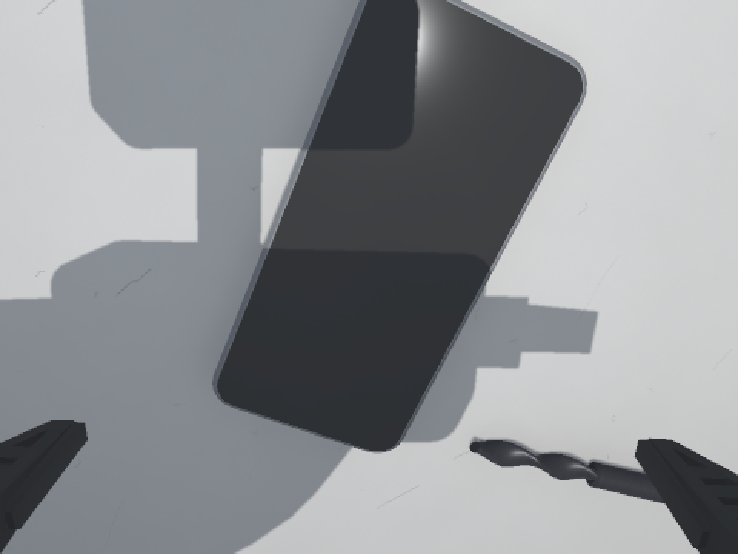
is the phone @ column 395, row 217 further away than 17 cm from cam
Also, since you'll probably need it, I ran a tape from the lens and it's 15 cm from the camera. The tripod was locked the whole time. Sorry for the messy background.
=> Nope
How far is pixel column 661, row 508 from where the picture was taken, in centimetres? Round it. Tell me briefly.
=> 20 cm.
